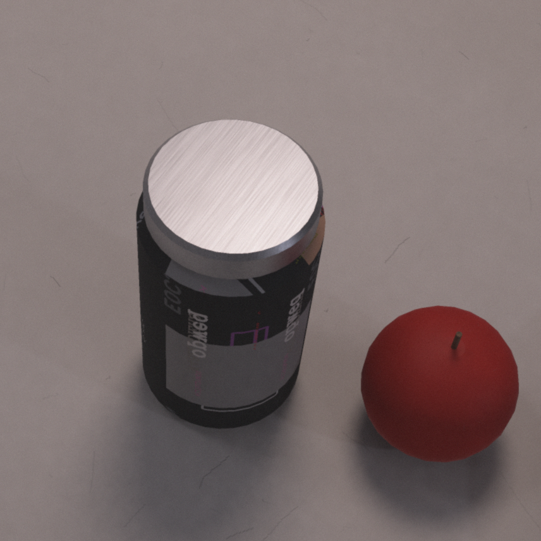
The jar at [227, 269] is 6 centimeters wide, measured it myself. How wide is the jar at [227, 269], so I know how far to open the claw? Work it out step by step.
Real size = 6.0 cm (your figure)
Answer: 6.0 cm
